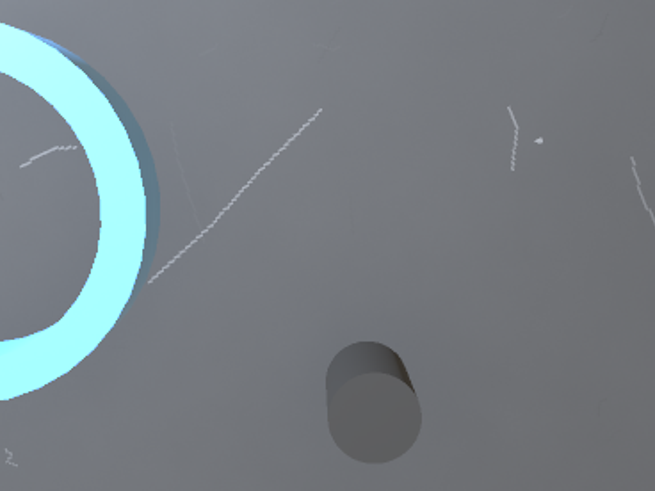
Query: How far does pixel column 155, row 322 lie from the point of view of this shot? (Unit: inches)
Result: 10.7 in or so.
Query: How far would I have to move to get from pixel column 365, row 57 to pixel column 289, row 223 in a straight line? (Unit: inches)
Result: 1.9 in
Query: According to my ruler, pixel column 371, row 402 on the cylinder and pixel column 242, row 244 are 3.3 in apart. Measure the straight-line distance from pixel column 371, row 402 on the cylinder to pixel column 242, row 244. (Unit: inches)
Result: Straight line: 3.3 in.
